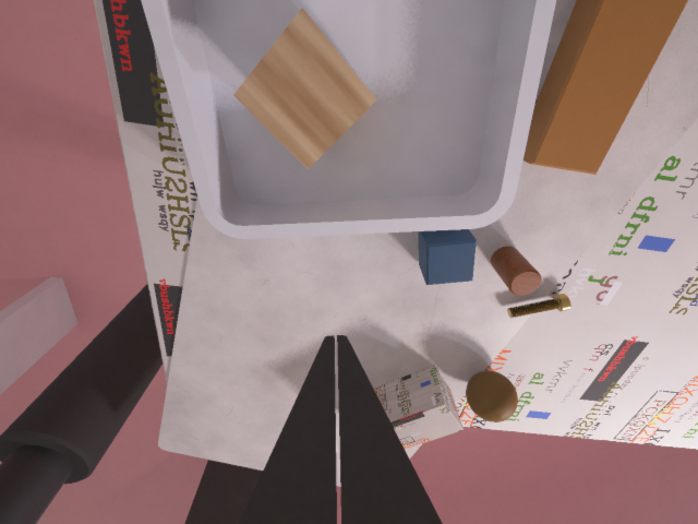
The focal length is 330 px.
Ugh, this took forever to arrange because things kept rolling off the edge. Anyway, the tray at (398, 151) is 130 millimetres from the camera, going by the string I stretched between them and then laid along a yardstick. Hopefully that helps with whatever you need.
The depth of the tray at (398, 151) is 130 millimetres.
